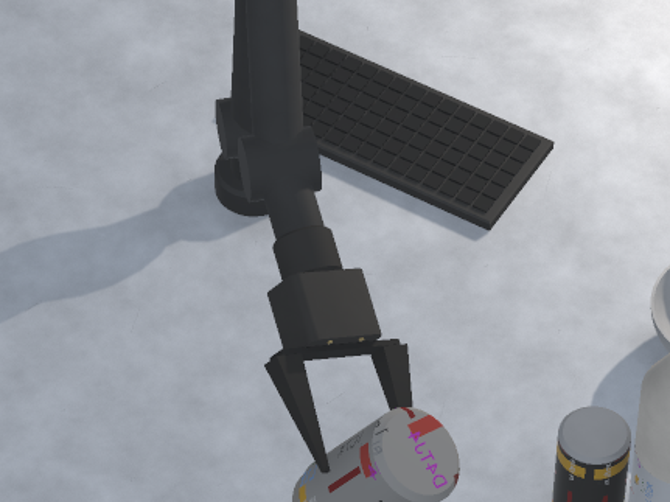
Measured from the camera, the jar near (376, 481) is 3.14m away.
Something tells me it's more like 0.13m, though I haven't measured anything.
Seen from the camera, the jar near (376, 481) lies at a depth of 3.14m.
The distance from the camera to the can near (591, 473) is 3.33m.
